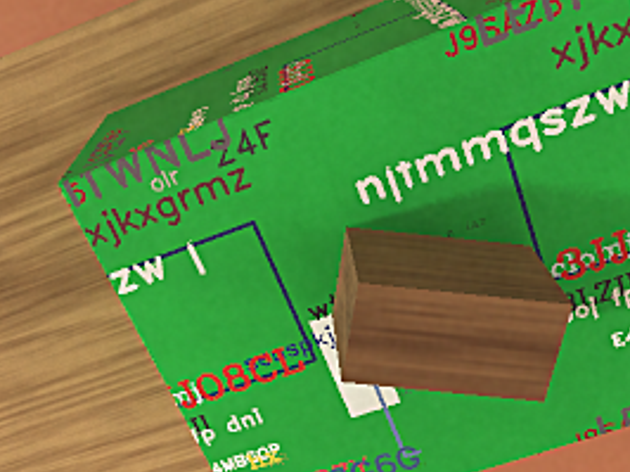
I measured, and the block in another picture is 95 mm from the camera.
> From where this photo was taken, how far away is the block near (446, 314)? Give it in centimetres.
19.7 cm
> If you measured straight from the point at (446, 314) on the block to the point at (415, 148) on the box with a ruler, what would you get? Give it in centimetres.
4.7 cm
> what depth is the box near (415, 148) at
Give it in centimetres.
21.4 cm
